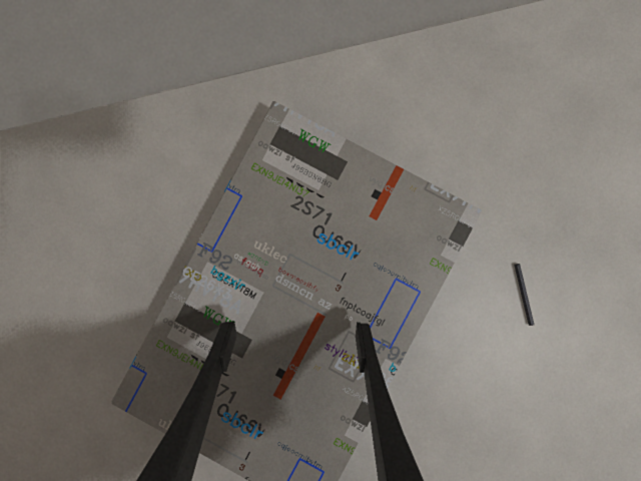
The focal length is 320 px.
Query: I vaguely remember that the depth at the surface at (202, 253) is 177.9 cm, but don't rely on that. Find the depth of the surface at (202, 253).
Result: Around 17.3 cm.
